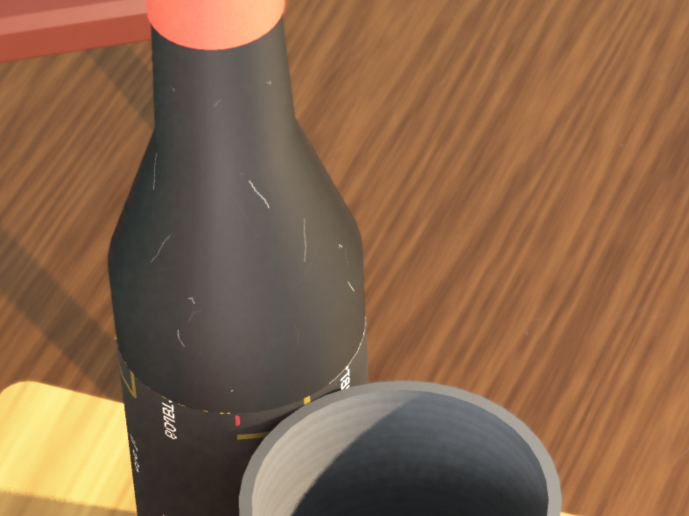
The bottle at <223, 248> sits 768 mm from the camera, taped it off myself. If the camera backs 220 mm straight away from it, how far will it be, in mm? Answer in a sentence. It works out to 988 mm.
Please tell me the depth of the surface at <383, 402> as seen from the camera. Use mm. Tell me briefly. Depth: 806 mm.
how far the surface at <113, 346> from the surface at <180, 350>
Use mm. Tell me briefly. Straight line: 1508 mm.
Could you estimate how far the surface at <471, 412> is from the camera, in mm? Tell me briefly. 802 mm.
